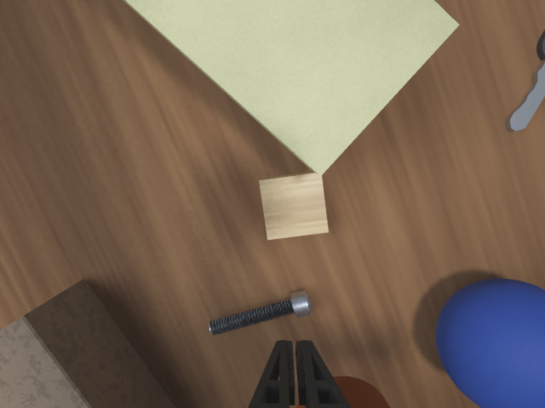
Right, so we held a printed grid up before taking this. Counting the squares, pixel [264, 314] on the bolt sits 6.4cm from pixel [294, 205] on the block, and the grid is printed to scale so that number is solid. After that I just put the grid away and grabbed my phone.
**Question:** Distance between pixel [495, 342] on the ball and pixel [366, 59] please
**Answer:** It comes to 12.3cm.

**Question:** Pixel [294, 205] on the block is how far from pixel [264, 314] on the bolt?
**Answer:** You said it's 6.4cm.

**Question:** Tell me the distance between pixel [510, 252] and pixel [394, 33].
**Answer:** I get 14.3cm.

